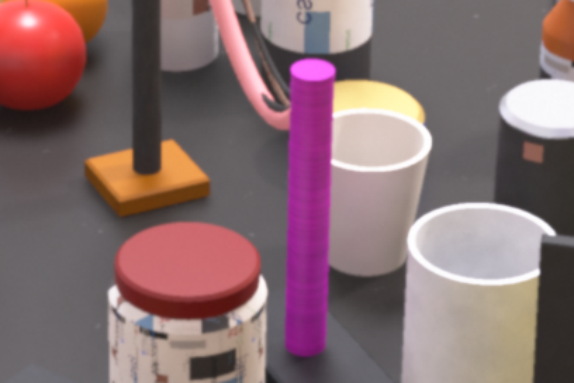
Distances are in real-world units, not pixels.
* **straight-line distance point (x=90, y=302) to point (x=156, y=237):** 21 cm.
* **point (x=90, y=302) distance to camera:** 167 cm.
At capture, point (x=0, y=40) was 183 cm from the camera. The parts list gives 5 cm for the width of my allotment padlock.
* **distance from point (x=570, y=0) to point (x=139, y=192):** 31 cm.
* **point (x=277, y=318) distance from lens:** 163 cm.
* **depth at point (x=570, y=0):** 179 cm.
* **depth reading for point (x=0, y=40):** 183 cm.
